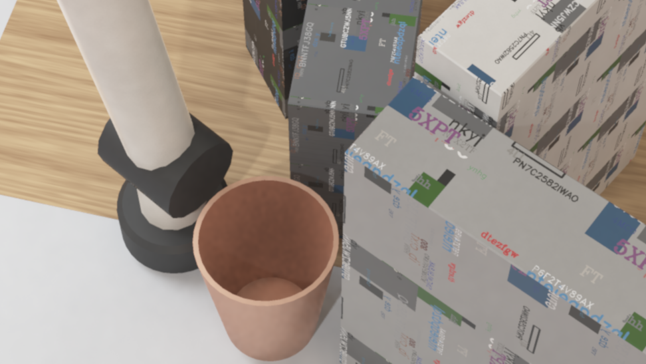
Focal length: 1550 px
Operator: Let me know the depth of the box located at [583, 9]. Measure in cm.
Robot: 75.8 cm
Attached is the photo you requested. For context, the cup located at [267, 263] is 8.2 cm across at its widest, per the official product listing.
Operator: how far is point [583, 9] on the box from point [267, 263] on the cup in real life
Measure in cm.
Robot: 32.6 cm
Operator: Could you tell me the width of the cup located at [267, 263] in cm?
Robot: 8.2 cm
